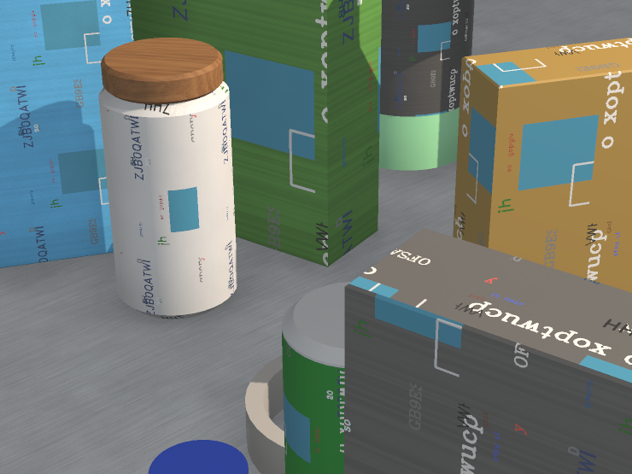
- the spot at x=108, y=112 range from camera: 630 millimeters
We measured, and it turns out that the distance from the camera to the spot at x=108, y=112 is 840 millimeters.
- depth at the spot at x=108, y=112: 840 millimeters
